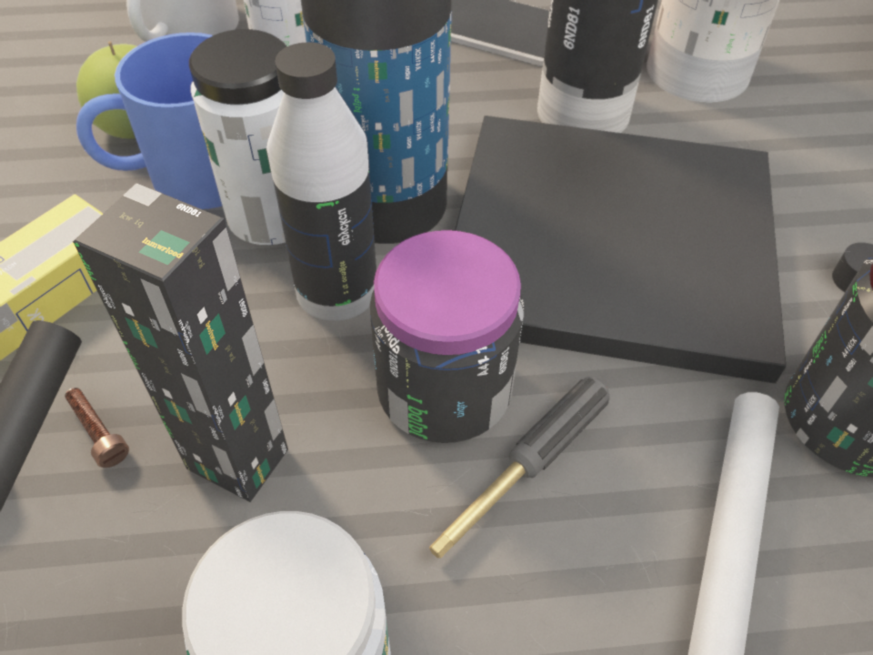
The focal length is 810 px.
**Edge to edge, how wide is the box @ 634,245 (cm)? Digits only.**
21.5

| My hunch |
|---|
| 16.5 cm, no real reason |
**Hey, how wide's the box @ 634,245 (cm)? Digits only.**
21.5

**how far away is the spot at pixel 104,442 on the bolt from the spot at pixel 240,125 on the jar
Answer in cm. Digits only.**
19.9

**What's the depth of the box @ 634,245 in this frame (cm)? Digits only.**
54.5

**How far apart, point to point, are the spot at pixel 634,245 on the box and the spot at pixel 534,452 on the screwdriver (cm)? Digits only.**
17.7

